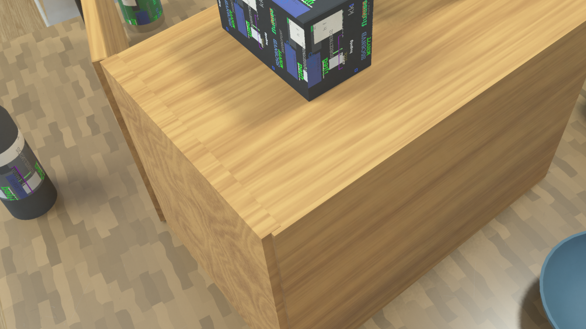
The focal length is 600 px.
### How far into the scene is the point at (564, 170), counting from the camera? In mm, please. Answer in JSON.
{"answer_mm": 712}

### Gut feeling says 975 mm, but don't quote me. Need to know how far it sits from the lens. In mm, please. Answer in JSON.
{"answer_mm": 712}

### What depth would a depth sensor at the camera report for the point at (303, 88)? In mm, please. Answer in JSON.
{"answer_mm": 457}

